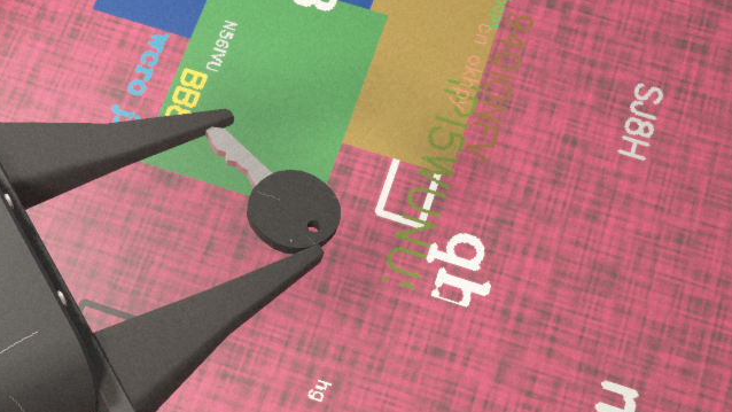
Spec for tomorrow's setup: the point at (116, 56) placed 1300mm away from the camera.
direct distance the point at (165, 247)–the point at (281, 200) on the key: 204mm
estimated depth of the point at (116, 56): 637mm
